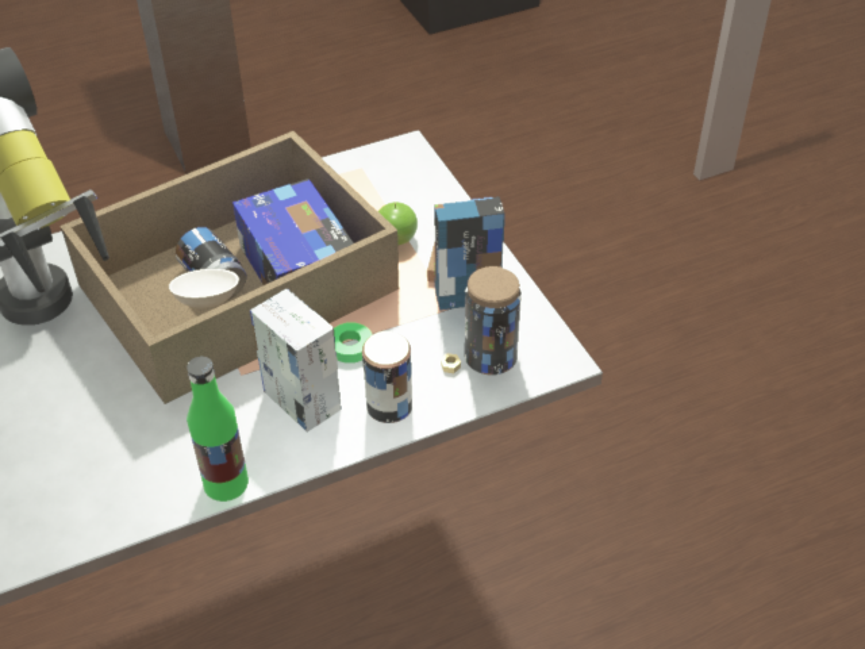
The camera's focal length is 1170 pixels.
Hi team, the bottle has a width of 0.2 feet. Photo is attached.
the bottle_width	0.2 feet.
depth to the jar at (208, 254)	6.1 feet.
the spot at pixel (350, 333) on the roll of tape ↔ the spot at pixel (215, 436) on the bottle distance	1.2 feet.
